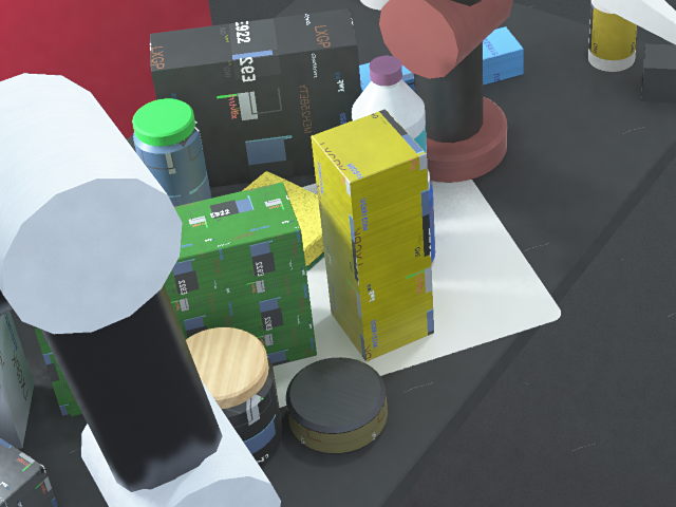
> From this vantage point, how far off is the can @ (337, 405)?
46.5in.
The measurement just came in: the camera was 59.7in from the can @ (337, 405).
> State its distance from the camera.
59.7in.
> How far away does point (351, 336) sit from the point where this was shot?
64.4in.
